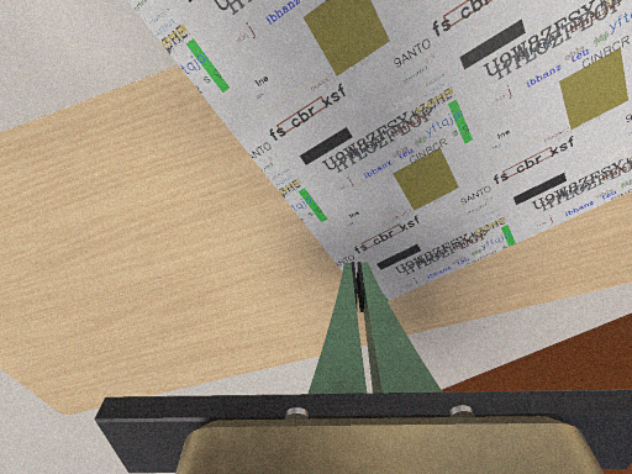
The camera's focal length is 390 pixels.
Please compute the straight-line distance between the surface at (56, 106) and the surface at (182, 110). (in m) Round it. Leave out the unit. 0.07
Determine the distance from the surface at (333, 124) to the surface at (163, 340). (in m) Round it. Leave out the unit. 0.22
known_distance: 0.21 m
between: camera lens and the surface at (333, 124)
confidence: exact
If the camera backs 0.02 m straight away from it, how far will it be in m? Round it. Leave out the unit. 0.23
